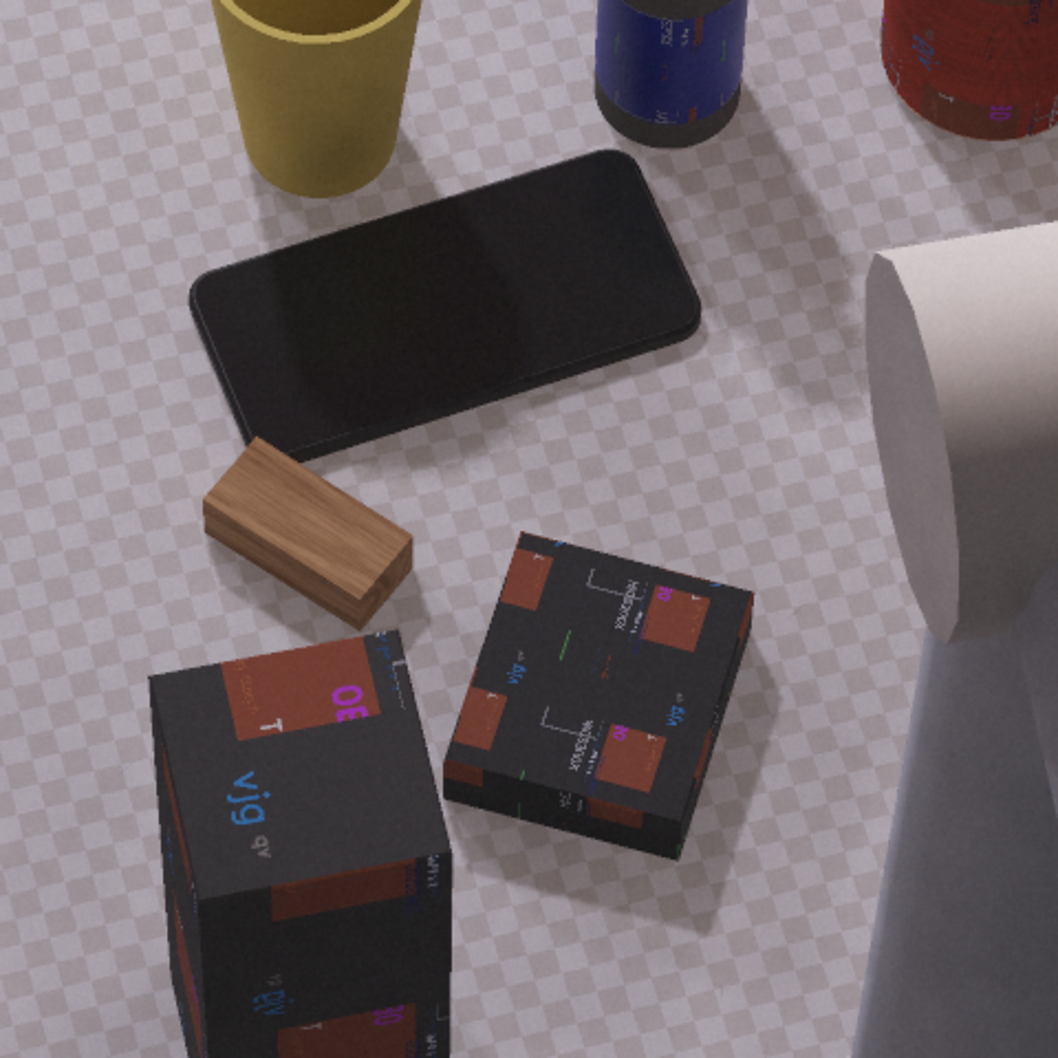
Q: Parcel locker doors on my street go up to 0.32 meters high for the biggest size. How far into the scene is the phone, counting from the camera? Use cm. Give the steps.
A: True size ≈ 15.4 cm
Endpoints: (218, 378), (668, 235)
Size in pixels = √((668 − 218)² + (378 − 235)²) = 472 px
Focal length ≈ 6460 px
Distance = focal length × true size ÷ size in pixels = 6460 × 15.4 ÷ 472 = 210.8 cm
